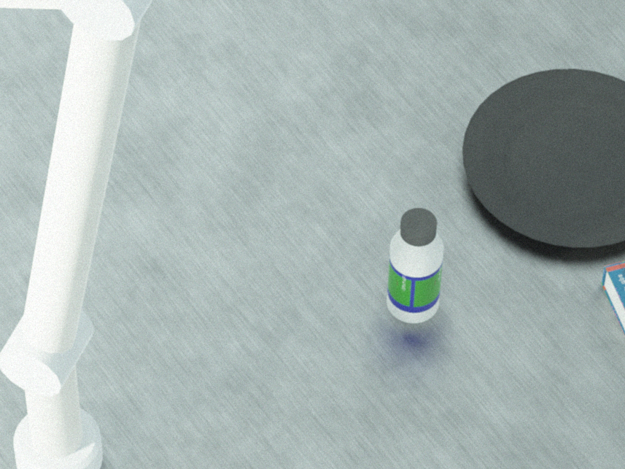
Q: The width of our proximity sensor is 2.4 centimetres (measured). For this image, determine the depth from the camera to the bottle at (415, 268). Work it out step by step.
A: Physical size: about 4.3 cm
Edge pixels: (388, 263), (441, 267)
Apparent size = sqrt((441 - 388)^2 + (267 - 263)^2) = 53 px
Focal length: about 2810 px
Depth = focal length * physical size / apparent size = 2810 * 4.3 / 53 = 228.0 cm
